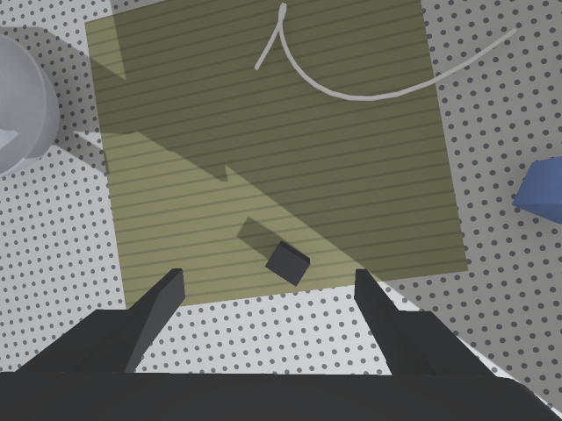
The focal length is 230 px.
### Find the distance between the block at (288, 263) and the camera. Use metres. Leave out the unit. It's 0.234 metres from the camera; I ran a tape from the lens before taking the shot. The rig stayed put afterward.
0.234

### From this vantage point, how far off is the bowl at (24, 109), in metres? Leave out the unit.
0.297

